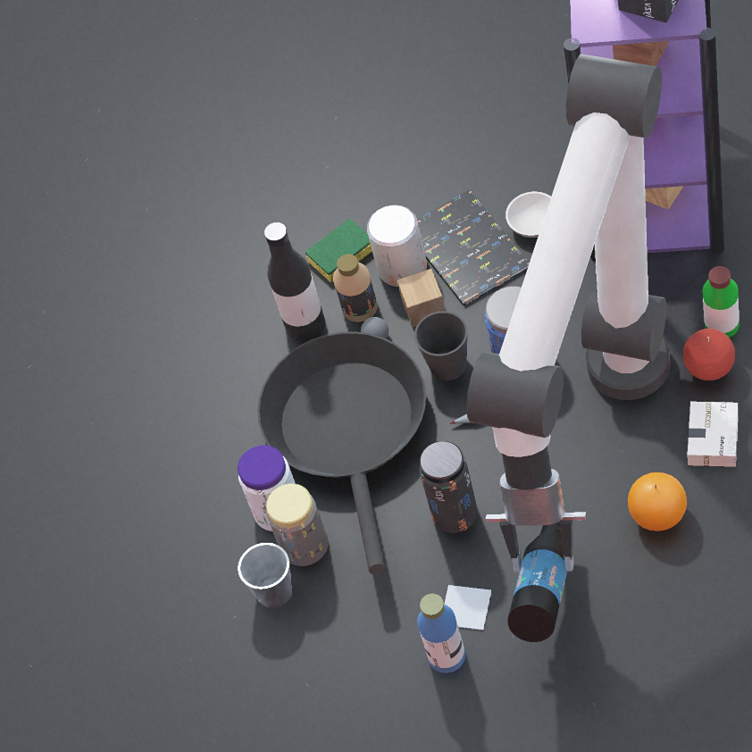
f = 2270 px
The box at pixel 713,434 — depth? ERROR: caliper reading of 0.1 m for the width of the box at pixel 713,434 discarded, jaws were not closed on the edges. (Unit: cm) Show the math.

Actual span ≈ 6.6 cm
Edges: (689, 432), (737, 435)
Apparent span = √((737 − 689)² + (435 − 432)²) = 48 px
Depth = focal length × actual span / apparent span = 2270 × 6.6 / 48 = 312.1 cm
